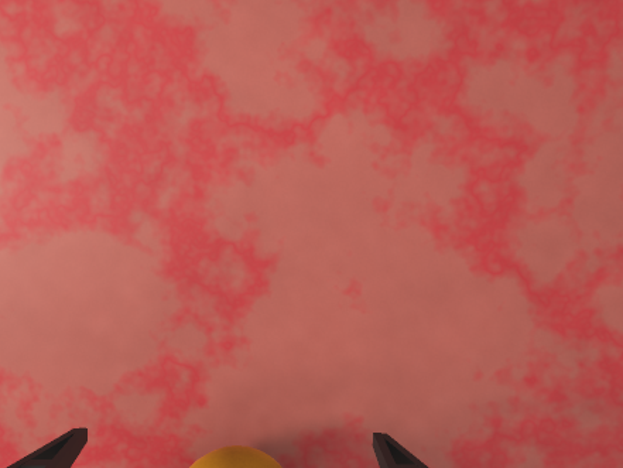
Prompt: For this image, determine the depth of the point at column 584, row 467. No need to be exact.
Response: 16 centimeters

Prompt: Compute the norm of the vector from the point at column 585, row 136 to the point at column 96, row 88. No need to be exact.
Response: 16 centimeters

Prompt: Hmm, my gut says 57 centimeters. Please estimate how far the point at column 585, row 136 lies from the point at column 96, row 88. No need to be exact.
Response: 16 centimeters

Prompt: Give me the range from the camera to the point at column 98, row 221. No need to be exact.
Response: 14 centimeters

